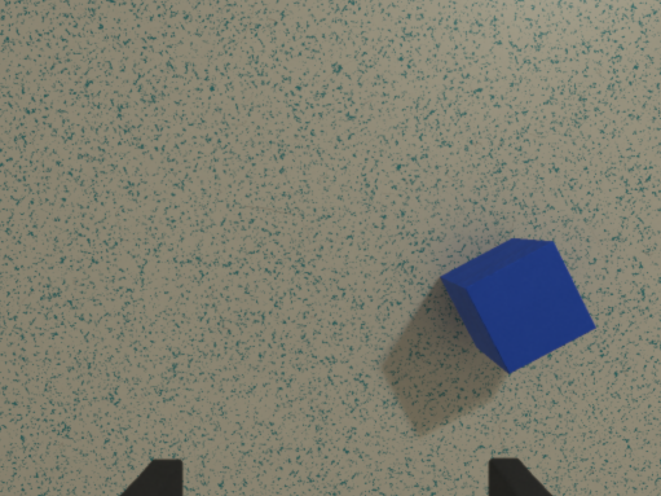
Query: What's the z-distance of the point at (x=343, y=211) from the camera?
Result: roughly 7.4 in
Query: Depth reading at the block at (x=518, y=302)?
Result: roughly 6.1 in
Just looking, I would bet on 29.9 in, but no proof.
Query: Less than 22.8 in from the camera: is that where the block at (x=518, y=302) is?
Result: yep
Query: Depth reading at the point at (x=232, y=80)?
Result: roughly 7.3 in
